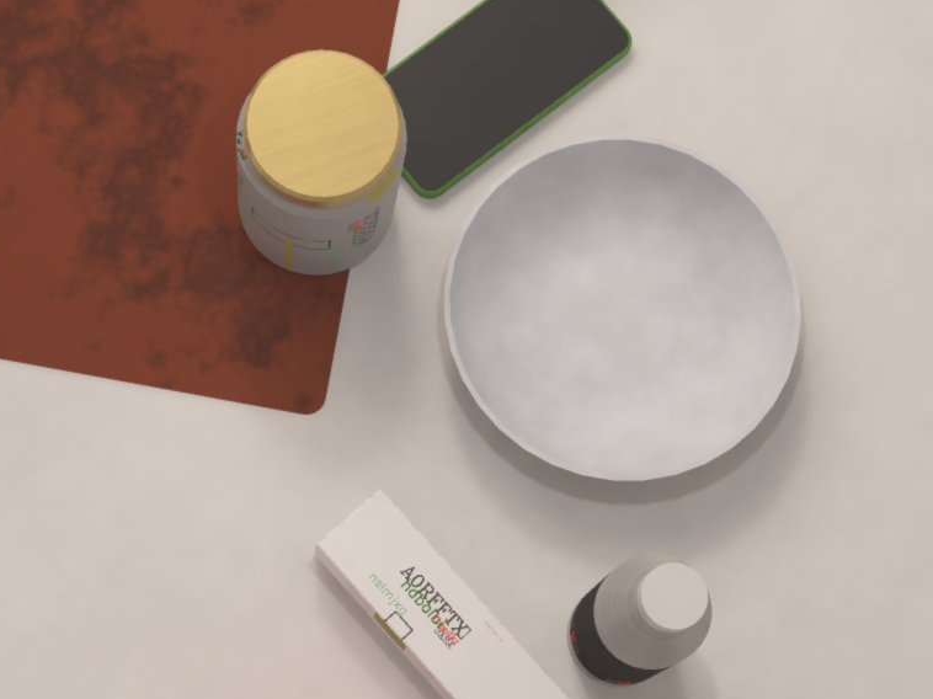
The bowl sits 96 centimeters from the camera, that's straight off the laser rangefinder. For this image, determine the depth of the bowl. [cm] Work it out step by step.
Depth = 96.0 cm, as given
Answer: 96.0 cm
